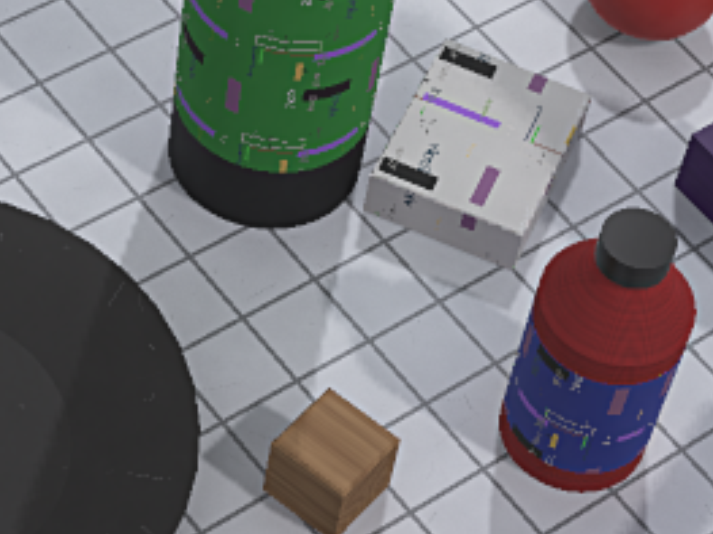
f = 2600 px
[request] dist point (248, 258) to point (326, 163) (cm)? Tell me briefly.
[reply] About 6 cm.
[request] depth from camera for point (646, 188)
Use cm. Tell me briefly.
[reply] Its depth is about 120 cm.
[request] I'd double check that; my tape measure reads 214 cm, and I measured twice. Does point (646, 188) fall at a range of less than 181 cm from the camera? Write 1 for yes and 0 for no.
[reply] 0
